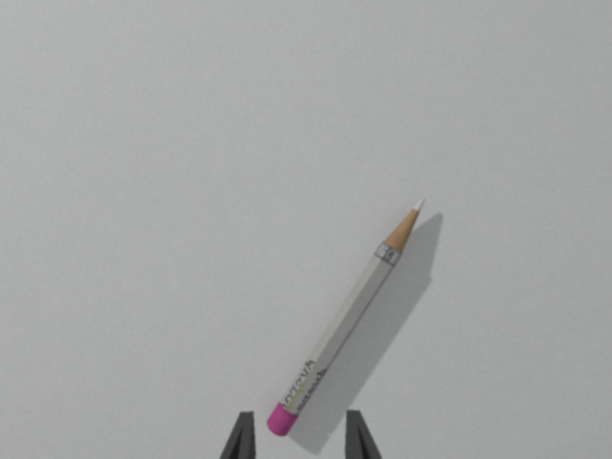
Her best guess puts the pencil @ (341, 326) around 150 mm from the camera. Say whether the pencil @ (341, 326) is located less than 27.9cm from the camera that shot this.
Yes
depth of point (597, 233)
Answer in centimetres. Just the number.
20.1
